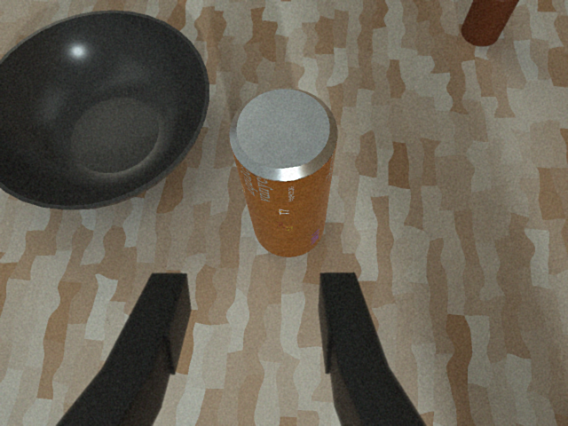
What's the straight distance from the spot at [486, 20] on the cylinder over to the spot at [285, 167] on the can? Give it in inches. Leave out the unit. 10.7
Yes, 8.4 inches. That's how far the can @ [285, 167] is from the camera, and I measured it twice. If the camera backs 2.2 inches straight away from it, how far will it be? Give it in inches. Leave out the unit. 10.6
